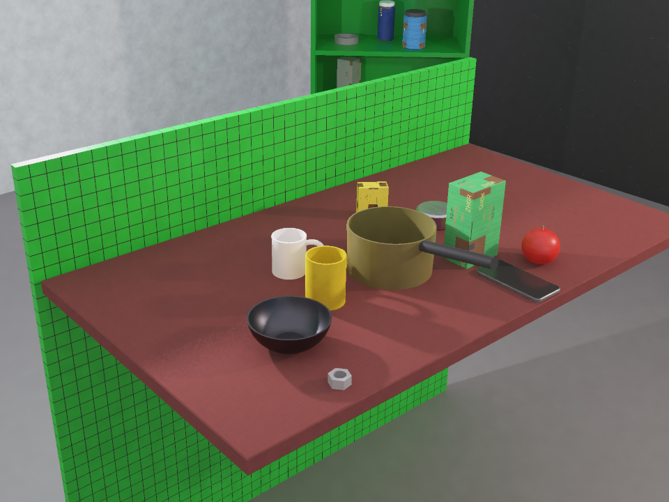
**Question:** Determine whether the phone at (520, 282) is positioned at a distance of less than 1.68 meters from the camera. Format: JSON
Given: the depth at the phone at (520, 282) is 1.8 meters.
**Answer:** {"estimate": false}

